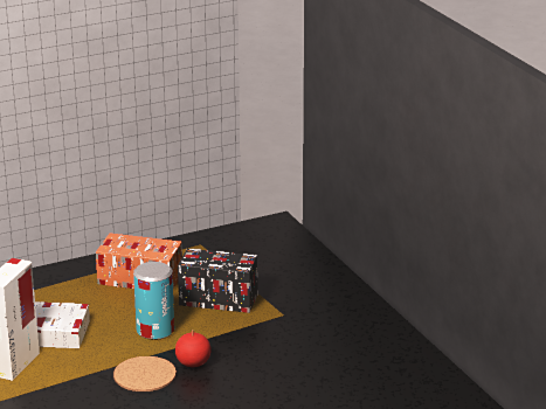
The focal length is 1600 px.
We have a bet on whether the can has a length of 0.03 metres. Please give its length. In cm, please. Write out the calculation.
Distance ≈ 272.9 cm
Endpoints: (152, 262), (155, 339)
Size in the image = √((155 − 152)² + (339 − 262)²) = 77 px
Actual size = distance × size in the image ÷ focal length = 272.9 × 77 ÷ 1600 = 13.1 cm
